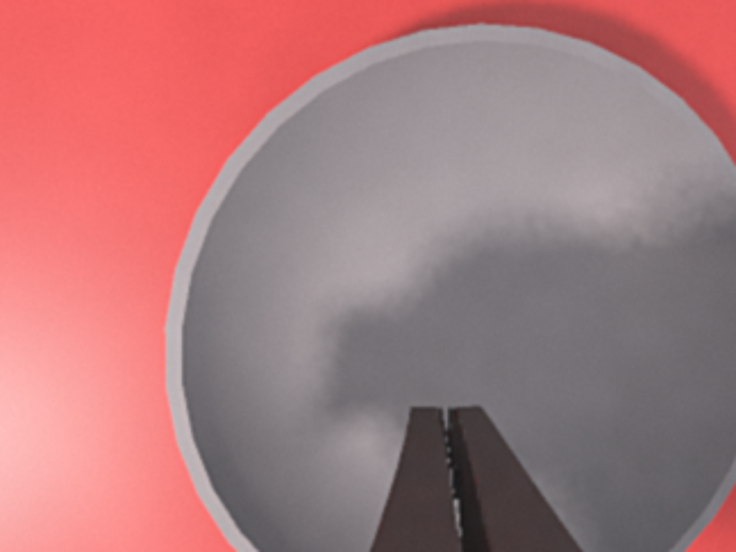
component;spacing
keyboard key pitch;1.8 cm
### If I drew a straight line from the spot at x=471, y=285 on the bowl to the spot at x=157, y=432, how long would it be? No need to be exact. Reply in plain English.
The Euclidean distance from the spot at x=471, y=285 on the bowl to the spot at x=157, y=432 measures 8 cm.

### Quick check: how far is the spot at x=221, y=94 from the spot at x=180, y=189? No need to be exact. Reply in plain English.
Going straight from the spot at x=221, y=94 to the spot at x=180, y=189 covers 2 cm.

